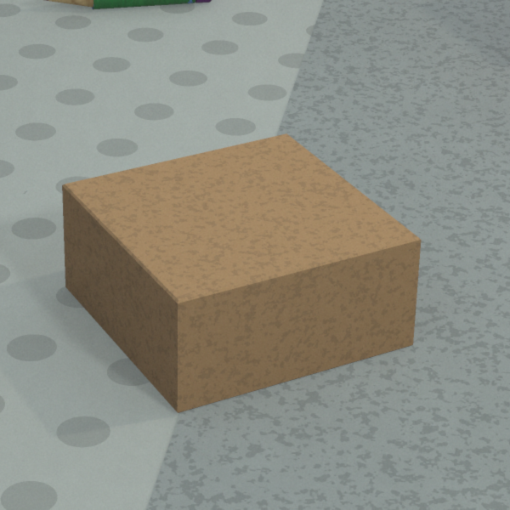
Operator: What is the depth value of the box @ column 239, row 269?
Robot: 674mm
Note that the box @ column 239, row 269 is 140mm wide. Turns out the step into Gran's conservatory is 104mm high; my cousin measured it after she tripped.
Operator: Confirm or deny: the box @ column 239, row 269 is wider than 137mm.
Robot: yes
